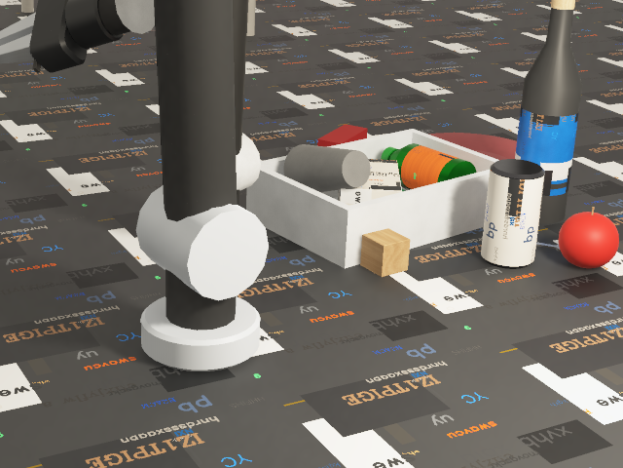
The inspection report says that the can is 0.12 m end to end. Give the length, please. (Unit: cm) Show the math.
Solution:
Physical size ~ 12.0 cm (given)
No estimate is needed, so the answer is 12.0 cm.
